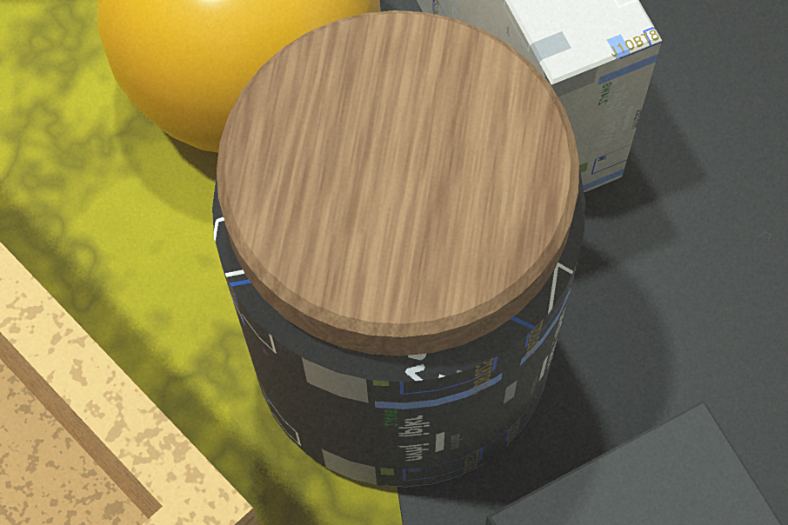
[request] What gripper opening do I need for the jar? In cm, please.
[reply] 7.6
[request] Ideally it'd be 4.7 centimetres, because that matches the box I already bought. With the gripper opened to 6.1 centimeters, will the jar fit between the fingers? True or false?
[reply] false
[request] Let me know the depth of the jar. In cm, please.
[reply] 29
